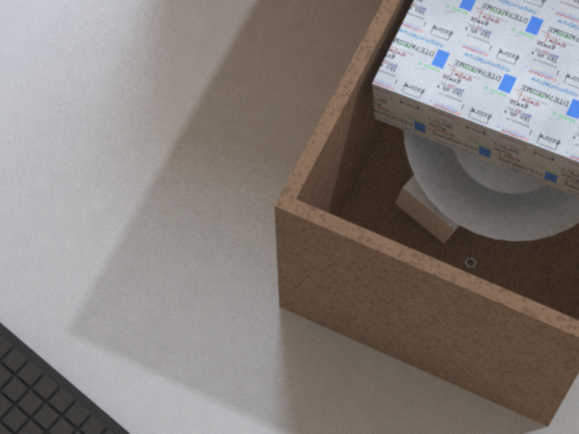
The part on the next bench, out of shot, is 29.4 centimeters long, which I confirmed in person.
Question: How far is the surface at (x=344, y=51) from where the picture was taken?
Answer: 140.1 centimeters.

